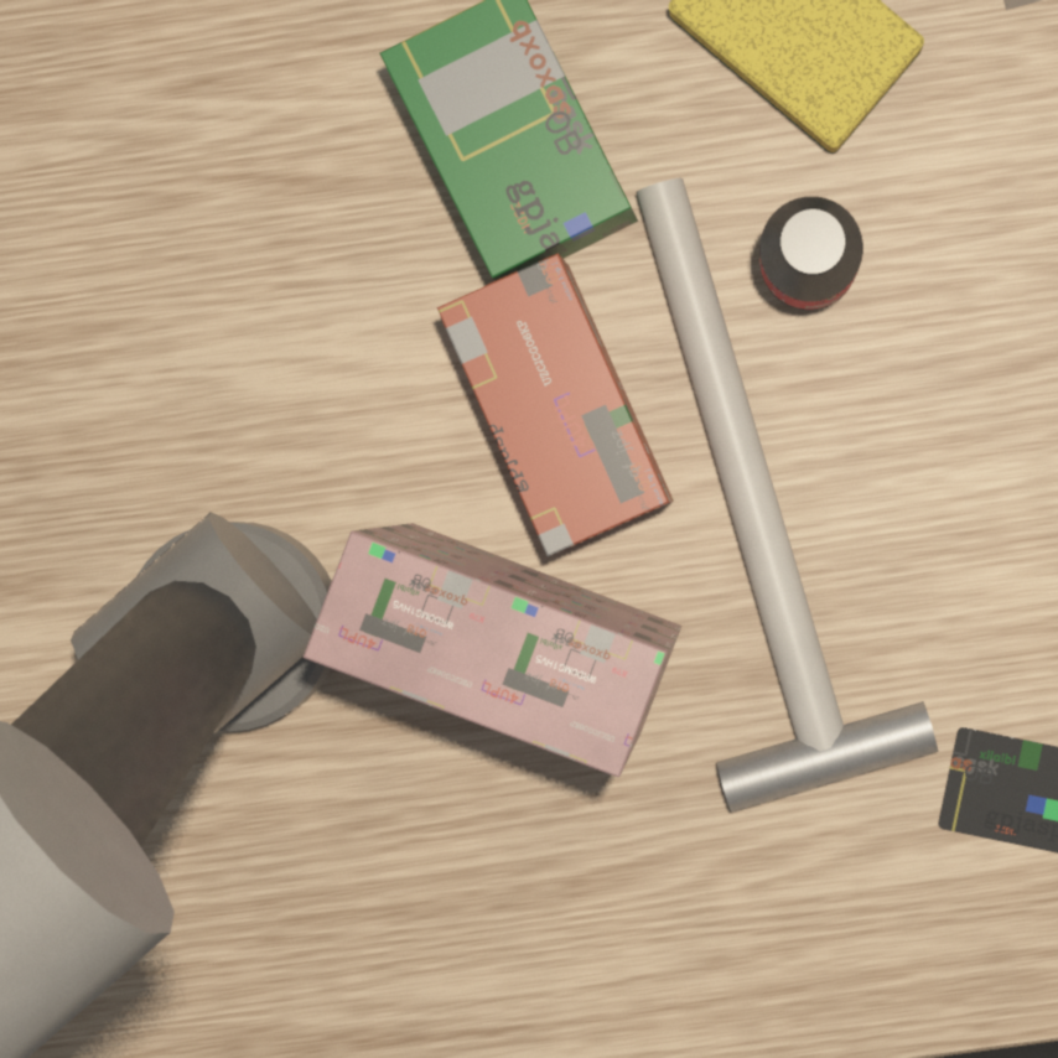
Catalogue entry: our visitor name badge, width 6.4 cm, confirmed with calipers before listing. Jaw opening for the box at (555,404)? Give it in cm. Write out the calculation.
Distance from the camera ≈ 130.7 cm
Edges: (493, 431), (617, 376)
Size in pixels = √((617 - 493)² + (431 - 376)²) = 136 px
Focal length ≈ 2680 px
True size = distance from the camera × size in pixels / focal length = 130.7 × 136 / 2680 = 6.6 cm
